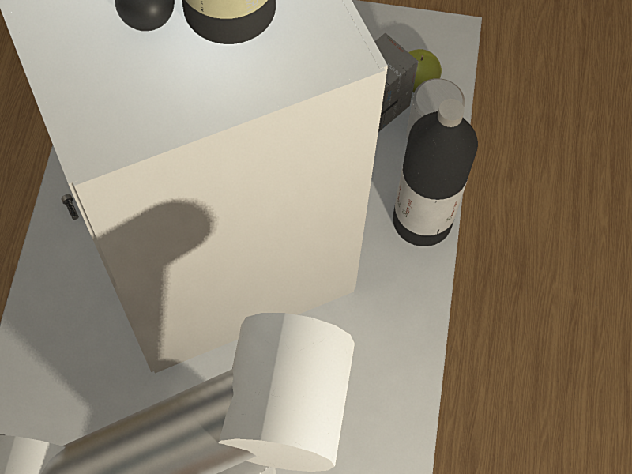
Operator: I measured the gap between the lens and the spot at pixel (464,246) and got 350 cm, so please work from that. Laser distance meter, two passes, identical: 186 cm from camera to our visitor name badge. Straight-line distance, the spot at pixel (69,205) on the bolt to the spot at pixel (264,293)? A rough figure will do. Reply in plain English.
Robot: Straight line: 50 cm.
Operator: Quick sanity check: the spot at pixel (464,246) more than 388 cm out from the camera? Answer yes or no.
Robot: no
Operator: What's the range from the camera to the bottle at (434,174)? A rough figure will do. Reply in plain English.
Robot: The camera is 183 cm from the bottle at (434,174).
